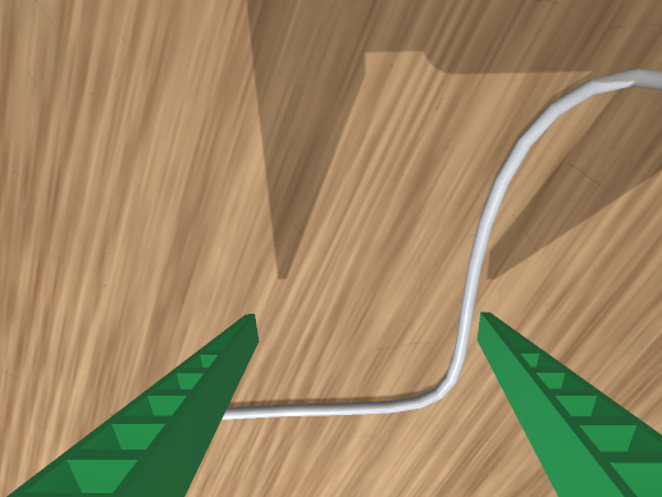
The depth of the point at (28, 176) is 6 inches.
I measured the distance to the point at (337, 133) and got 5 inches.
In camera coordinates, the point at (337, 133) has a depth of 5 inches.
